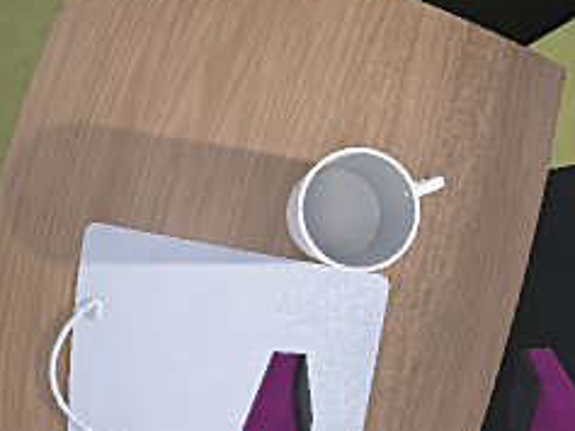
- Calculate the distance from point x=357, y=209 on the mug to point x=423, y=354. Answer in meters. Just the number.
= 0.147
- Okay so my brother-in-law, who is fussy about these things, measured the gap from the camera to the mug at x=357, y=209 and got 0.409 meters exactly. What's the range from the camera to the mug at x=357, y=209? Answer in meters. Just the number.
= 0.409
